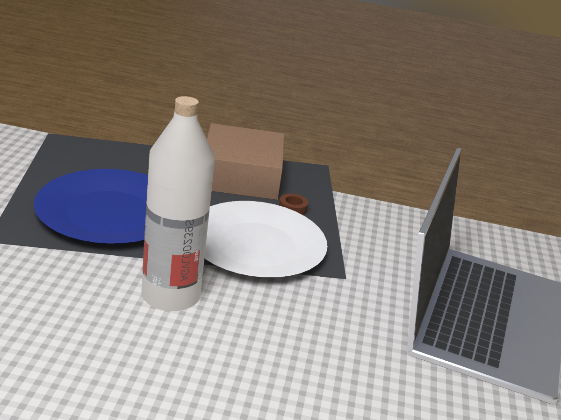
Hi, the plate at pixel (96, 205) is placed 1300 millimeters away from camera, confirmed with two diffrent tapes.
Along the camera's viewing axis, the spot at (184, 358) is 1014 millimeters out.
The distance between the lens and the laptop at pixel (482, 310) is 1179 millimeters.
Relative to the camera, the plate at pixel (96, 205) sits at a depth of 1300 millimeters.
